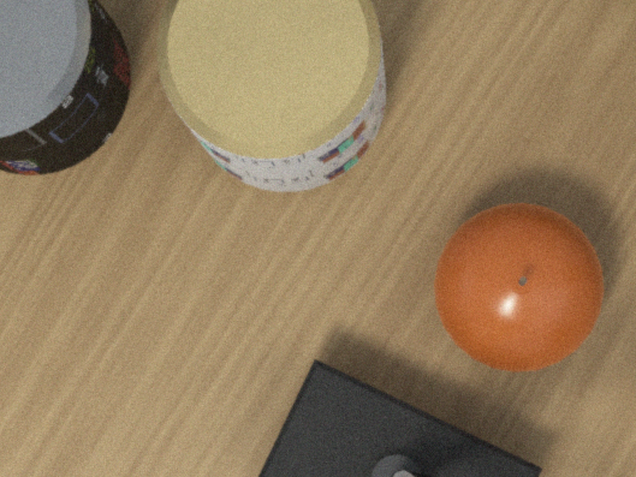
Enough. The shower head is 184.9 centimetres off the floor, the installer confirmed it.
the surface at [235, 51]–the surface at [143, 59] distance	12 centimetres
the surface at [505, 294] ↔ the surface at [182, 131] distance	14.7 centimetres
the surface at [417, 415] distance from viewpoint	78.3 centimetres
